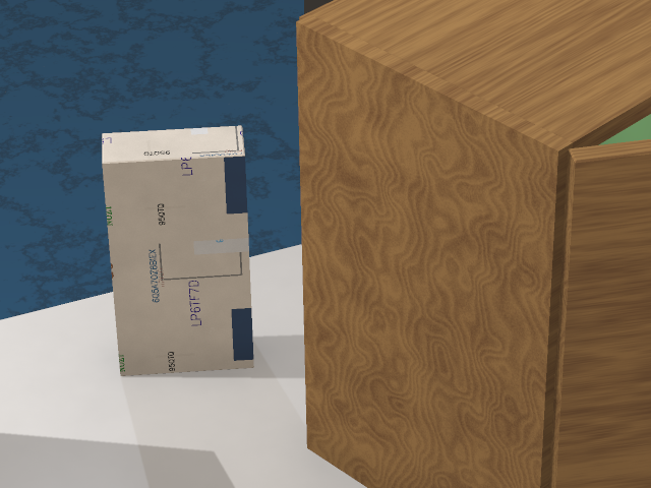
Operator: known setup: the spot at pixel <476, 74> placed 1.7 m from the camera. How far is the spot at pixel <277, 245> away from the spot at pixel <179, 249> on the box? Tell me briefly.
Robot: 2.21 m
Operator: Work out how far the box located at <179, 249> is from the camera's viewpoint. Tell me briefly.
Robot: 2.04 m.
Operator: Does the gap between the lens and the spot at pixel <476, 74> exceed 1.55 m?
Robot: yes
